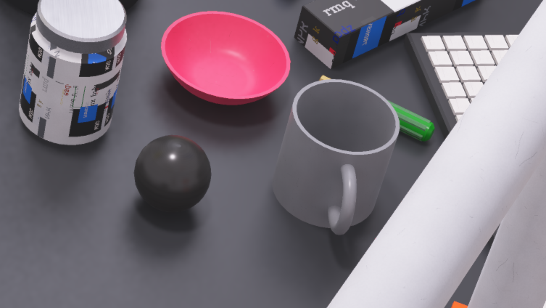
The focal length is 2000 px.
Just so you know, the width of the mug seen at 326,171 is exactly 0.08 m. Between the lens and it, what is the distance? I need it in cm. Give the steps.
True size = 8.0 cm (from the question)
Edge pixels: (283, 137), (385, 171)
Apparent size = sqrt((385 - 283)^2 + (171 - 137)^2) = 108 px
Distance = focal length * true size / apparent size = 2000 * 8.0 / 108 = 148.1 cm
